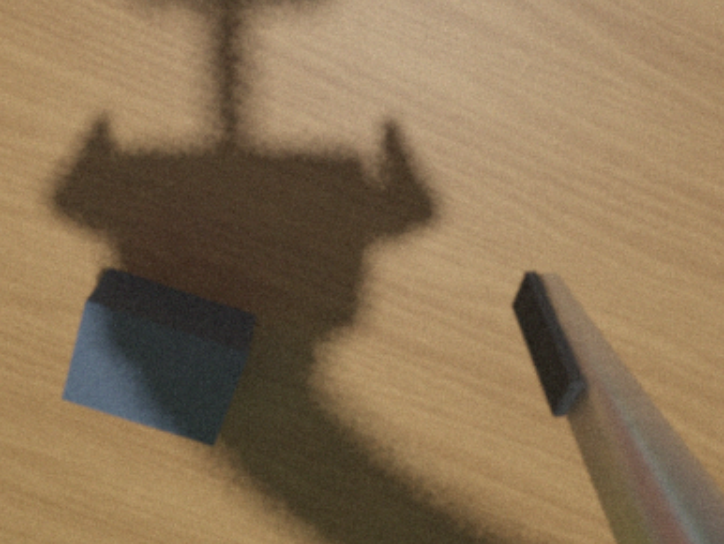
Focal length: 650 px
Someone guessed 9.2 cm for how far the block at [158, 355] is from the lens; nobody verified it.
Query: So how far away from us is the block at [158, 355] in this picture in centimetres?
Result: 22.4
